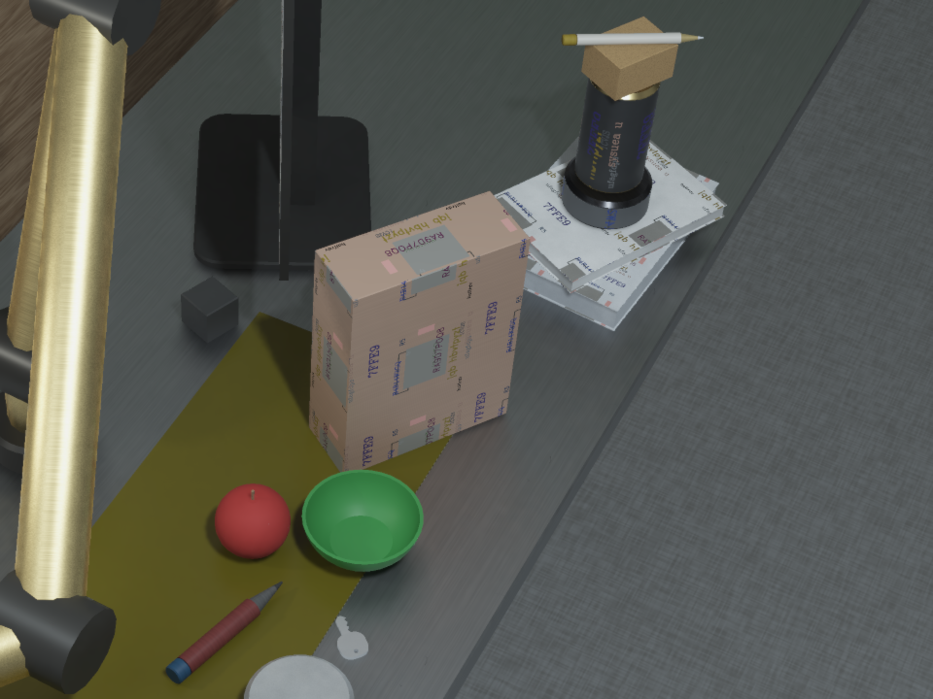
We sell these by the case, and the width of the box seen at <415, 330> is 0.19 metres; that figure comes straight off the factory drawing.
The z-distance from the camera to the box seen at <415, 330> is 1.69 metres.
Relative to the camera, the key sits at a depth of 1.66 metres.
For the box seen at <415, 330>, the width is 0.19 metres.
